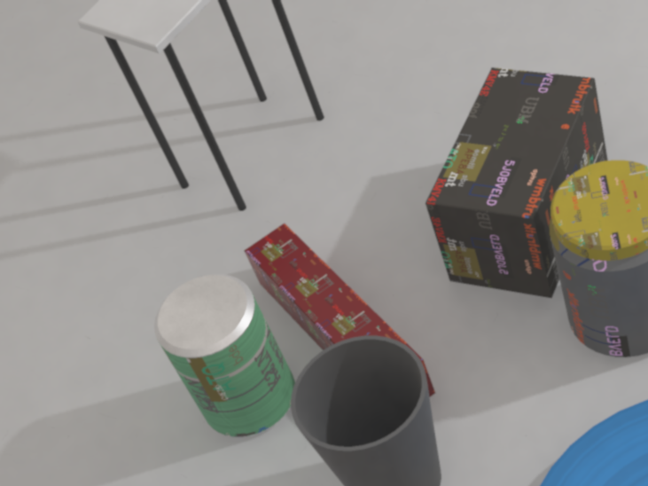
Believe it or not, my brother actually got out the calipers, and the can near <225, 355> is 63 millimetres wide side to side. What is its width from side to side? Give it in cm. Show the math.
Actual size ≈ 6.3 cm (your figure)
No estimate is needed, so the answer is 6.3 cm.
